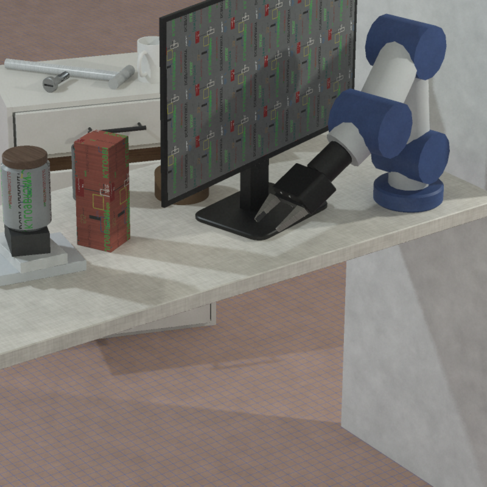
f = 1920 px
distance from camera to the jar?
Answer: ~3.34 m
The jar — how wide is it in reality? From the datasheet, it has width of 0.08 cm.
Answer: It looks closer to 0.08 m, so I'd double-check that 0.08 cm.
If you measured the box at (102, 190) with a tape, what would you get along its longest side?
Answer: ~0.22 m
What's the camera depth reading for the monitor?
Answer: ~3.49 m
